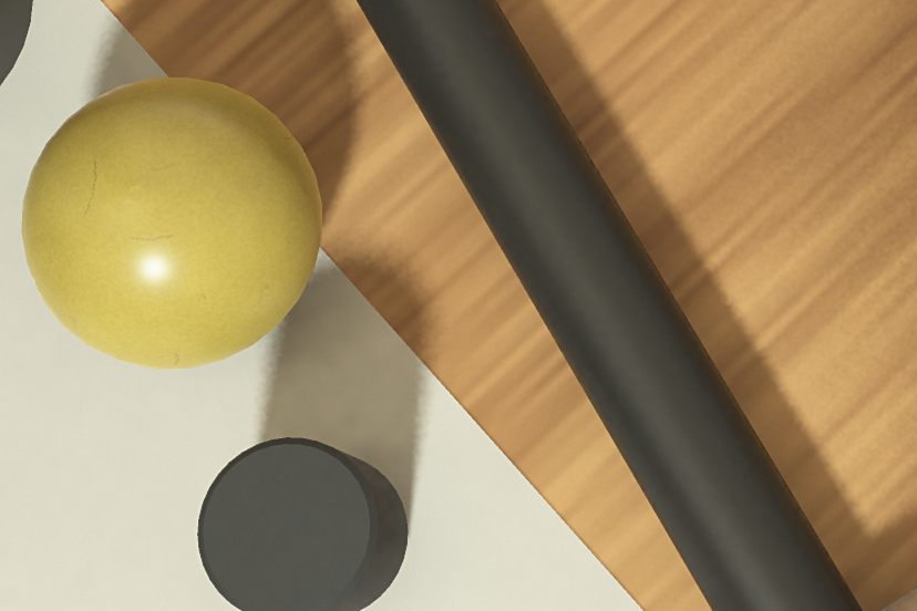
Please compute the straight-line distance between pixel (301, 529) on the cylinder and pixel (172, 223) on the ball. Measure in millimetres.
60 mm.
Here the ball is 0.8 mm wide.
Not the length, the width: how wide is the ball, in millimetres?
Roughly 55 mm. The 0.8 mm figure must have the wrong number or unit.
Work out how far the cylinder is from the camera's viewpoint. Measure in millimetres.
353 mm.
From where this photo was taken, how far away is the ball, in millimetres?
355 mm.
